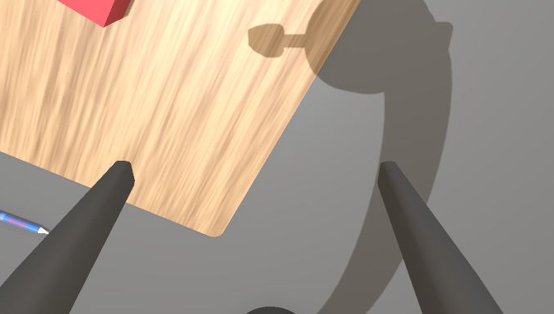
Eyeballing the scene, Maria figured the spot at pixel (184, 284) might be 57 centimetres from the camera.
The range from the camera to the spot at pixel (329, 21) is 33.2 centimetres.
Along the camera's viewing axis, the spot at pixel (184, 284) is 49.6 centimetres out.
